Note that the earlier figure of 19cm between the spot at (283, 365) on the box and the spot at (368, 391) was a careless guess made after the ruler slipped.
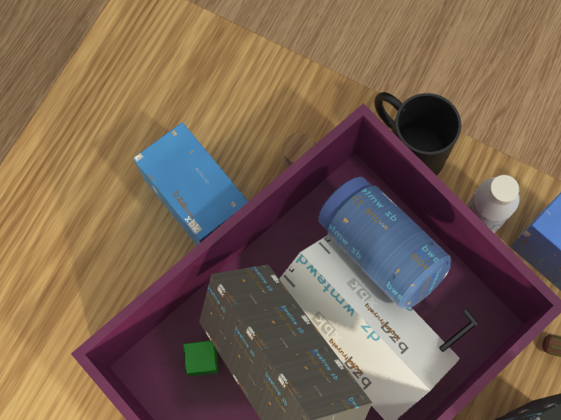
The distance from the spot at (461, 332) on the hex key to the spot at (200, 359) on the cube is 28cm.
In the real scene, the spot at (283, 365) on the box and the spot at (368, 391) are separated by 16cm, point to point.
